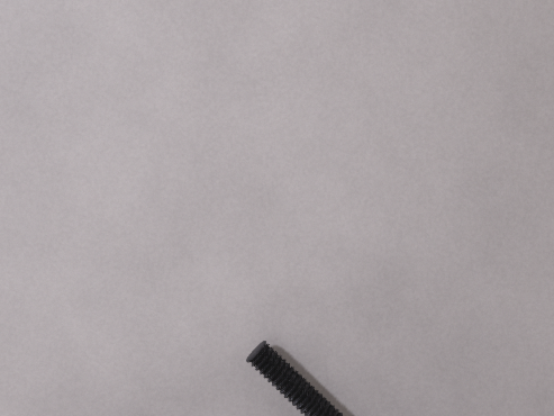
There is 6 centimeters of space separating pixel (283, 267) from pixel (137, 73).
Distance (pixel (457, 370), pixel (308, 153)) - 6.8 centimeters
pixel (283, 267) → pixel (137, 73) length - 6 centimeters
